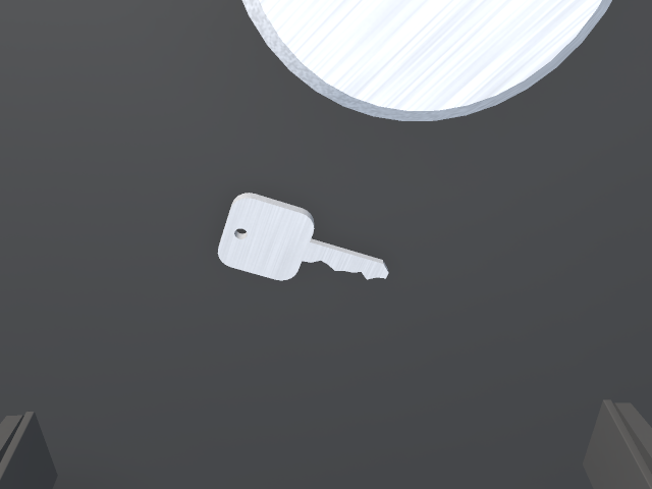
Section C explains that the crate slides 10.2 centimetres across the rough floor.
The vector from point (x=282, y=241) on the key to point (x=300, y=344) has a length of 4.7 centimetres.
